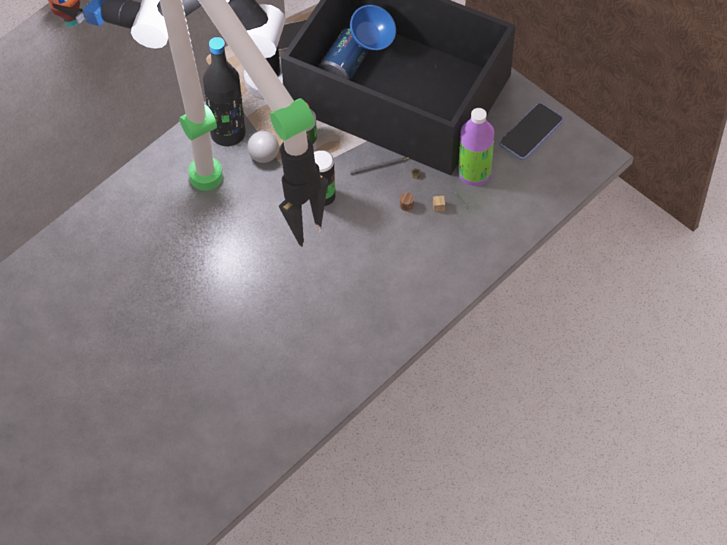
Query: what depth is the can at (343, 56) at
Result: Approximately 12.8 feet.
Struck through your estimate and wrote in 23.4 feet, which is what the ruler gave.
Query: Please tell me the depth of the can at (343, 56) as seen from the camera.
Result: 23.4 feet.
